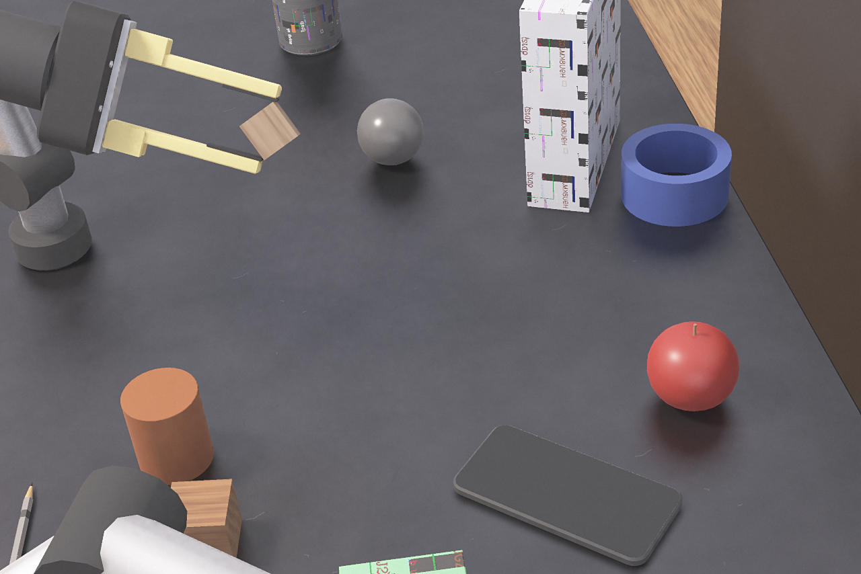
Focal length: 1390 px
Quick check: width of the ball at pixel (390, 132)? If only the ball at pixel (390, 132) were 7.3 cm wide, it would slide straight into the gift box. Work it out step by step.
Distance from the camera ≈ 137.4 cm
Endpoints: (357, 131), (423, 131)
Size in the image = 423 - 357 = 66 px
Physical size = distance from the camera * size in the image / focal length = 137.4 * 66 / 1390 = 6.5 cm
